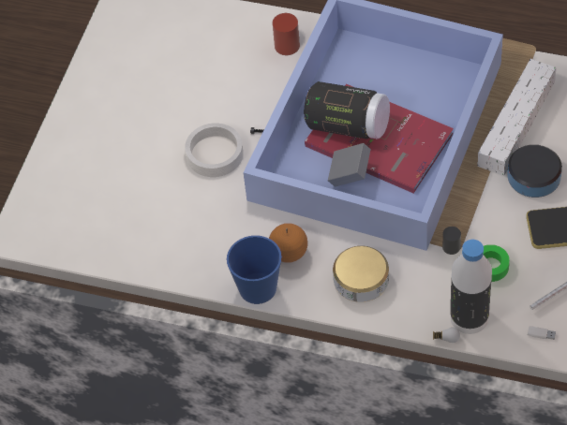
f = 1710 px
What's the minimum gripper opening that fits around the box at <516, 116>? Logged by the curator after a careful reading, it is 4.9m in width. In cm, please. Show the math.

4.9m can't be right, so I'll go by the picture.
Depth: about 275.7 cm
Opposite edges: (502, 109), (530, 124)
Span in the image = sqrt((530 - 502)^2 + (124 - 109)^2) = 32 px
Physical span = depth * span in the image / focal length = 275.7 * 32 / 1710 = 5.2 cm
